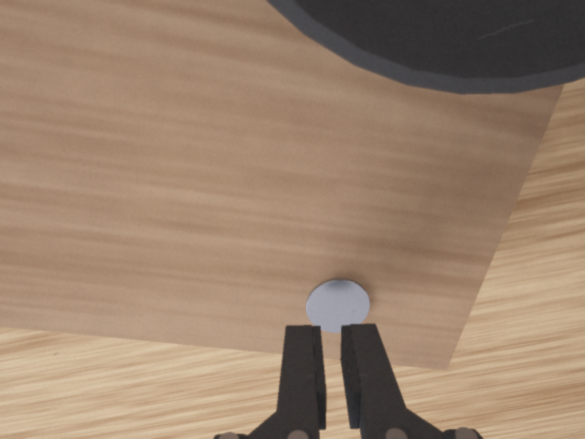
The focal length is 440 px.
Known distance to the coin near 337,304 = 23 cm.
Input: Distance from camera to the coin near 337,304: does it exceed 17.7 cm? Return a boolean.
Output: True
